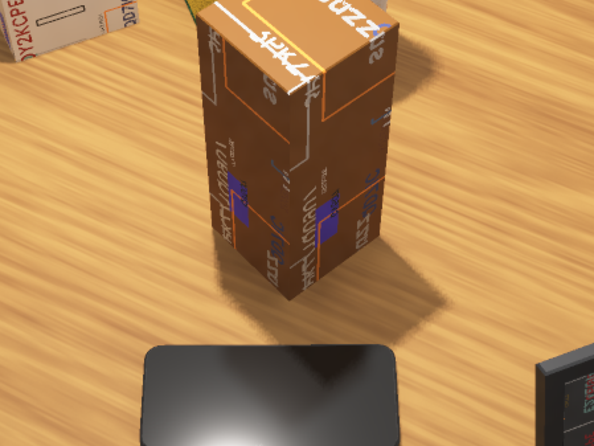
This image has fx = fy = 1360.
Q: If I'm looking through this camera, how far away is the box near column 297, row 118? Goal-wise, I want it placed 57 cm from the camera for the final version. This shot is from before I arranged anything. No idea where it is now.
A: 68.4 cm.
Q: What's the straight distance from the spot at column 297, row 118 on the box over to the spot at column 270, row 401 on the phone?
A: 17.3 cm.
